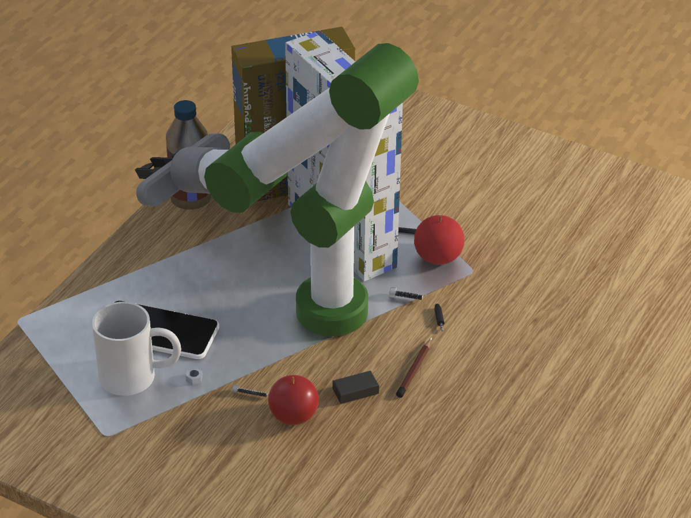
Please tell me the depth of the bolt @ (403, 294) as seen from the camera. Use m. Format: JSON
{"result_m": 2.37}
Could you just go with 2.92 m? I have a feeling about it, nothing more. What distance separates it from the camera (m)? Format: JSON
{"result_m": 2.37}
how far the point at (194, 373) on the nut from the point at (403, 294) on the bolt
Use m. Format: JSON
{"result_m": 0.31}
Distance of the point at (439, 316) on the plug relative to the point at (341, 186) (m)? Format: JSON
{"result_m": 0.27}
